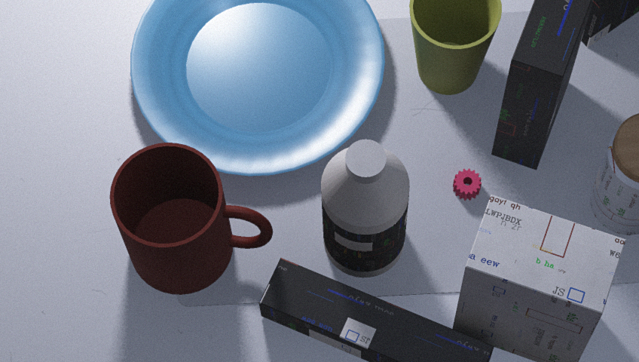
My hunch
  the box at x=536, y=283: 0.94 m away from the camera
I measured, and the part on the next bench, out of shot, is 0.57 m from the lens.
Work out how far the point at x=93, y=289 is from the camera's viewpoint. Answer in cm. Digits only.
125.8
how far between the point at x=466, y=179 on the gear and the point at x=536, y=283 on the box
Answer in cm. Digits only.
21.2
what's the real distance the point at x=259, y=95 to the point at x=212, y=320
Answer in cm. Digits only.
20.4
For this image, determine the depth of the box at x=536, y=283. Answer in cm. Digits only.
108.1
